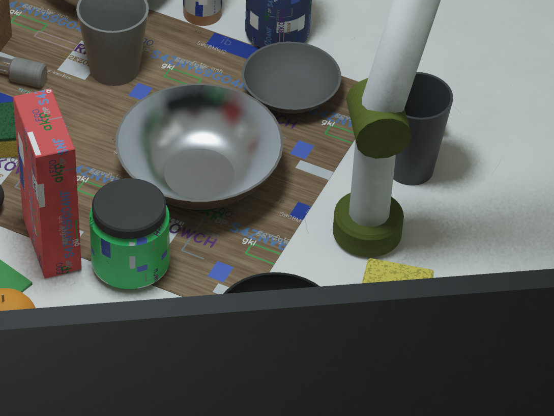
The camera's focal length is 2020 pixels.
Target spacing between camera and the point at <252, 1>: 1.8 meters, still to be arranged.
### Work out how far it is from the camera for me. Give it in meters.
2.39

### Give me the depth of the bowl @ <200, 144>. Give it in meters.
2.31

